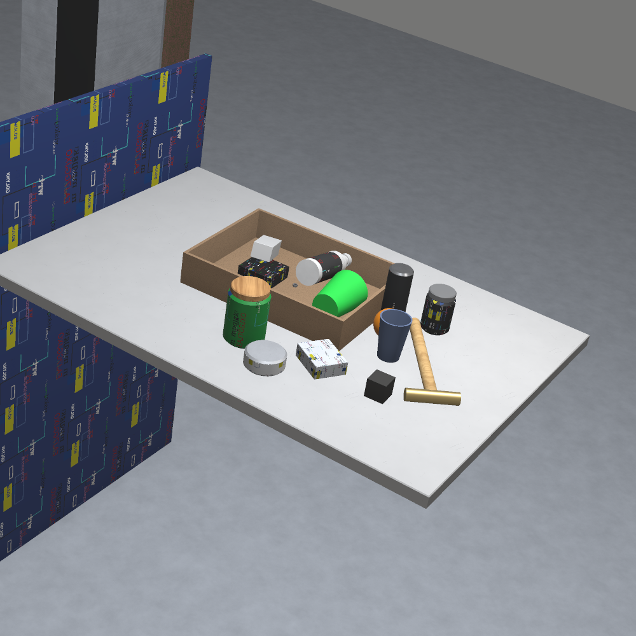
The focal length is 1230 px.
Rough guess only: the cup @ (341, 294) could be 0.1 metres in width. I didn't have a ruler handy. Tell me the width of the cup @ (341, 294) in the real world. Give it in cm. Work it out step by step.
Distance from the camera ≈ 260.4 cm
Edges: (327, 283), (355, 308)
Span in pixels = √((355 − 327)² + (308 − 283)²) = 38 px
True span = distance from the camera × span in pixels / focal length = 260.4 × 38 / 1230 = 8.0 cm
